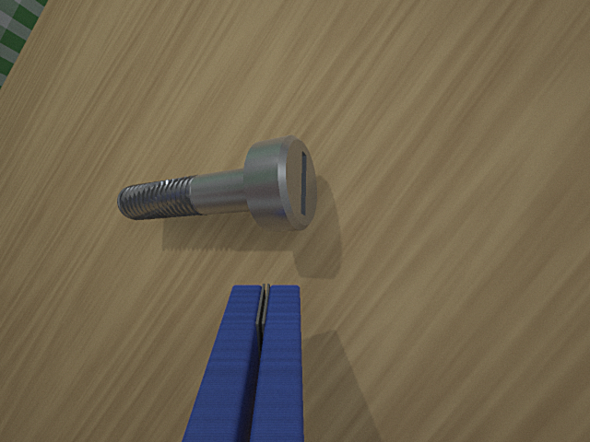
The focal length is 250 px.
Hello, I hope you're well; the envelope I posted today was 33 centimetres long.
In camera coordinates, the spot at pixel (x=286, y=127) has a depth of 13.2 centimetres.
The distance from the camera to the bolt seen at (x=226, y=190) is 10.3 centimetres.
